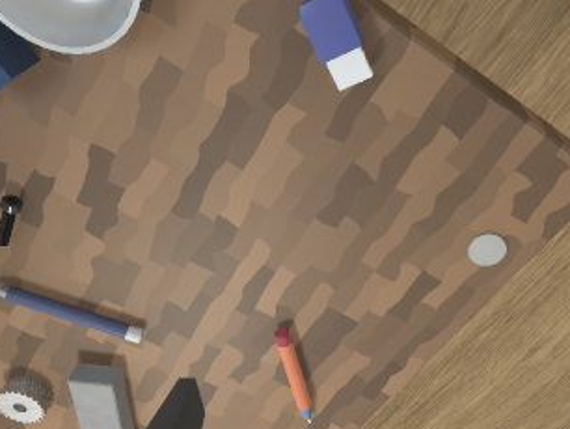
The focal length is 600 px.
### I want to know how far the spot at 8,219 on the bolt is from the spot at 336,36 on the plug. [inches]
9.9

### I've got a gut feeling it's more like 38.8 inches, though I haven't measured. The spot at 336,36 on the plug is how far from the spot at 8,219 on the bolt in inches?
9.9

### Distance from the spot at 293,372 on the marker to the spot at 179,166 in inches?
7

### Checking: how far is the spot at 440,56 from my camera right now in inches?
13.3

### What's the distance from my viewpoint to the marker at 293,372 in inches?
18.2

